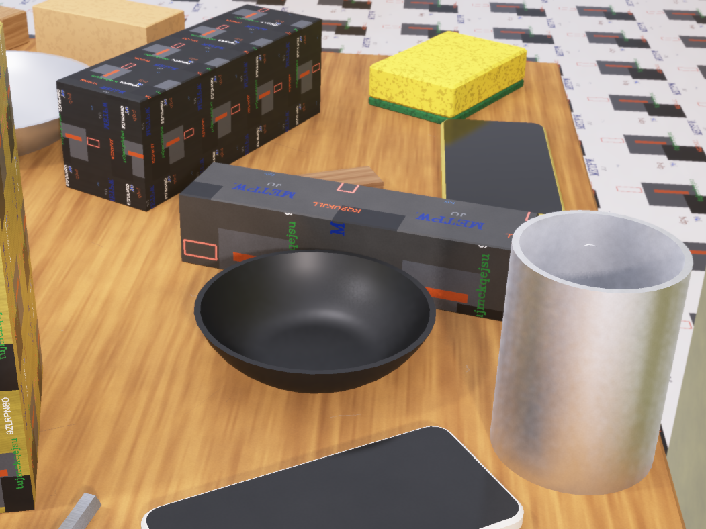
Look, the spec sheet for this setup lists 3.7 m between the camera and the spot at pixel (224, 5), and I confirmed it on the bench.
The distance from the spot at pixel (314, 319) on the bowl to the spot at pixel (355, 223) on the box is 0.06 m.
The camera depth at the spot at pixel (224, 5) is 3.7 m.
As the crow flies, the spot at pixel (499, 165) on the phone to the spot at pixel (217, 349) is 0.34 m.
